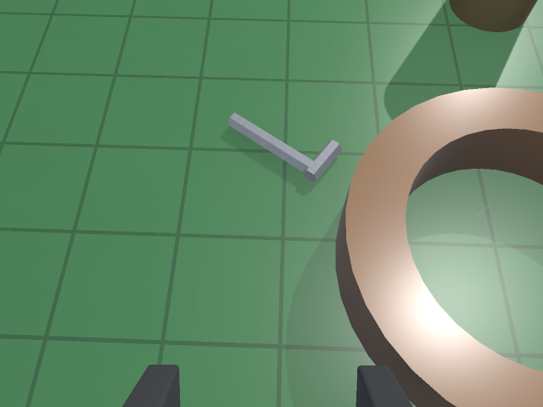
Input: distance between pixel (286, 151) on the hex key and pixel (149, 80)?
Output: approx 0.07 m
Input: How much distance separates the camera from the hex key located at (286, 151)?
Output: Its depth is about 0.17 m.
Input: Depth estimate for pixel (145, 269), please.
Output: 0.15 m from the camera.
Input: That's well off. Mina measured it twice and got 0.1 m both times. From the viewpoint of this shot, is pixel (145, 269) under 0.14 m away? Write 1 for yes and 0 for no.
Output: 1
